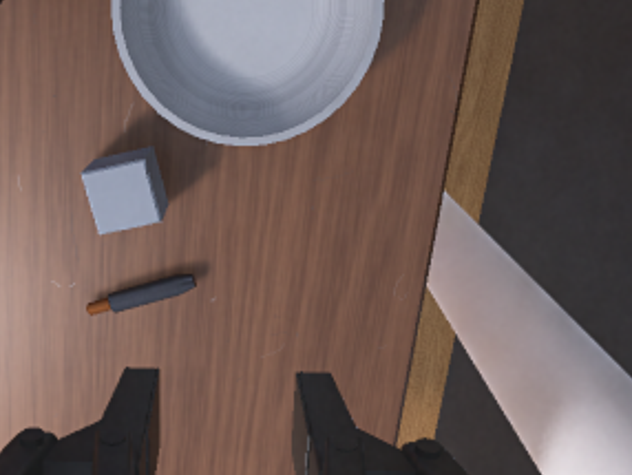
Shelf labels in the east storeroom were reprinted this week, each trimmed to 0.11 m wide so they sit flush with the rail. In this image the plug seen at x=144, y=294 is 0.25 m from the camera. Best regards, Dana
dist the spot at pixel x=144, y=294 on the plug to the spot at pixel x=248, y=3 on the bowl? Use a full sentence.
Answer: A string stretched from the spot at pixel x=144, y=294 on the plug to the spot at pixel x=248, y=3 on the bowl would measure 0.107 m.
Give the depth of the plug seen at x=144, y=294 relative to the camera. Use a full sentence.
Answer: Seen from the camera, the plug seen at x=144, y=294 lies at a depth of 0.25 m.
